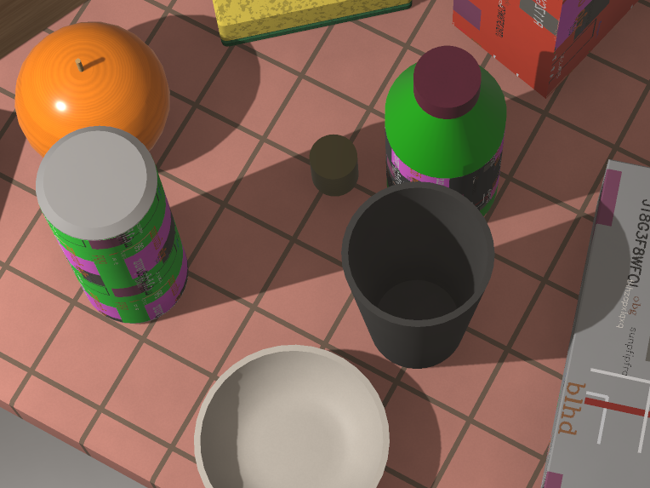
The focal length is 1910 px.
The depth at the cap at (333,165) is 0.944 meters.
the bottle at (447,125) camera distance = 0.855 meters
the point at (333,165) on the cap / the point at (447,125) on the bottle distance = 0.103 meters
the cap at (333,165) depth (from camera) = 0.944 meters
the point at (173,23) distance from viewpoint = 1 meter
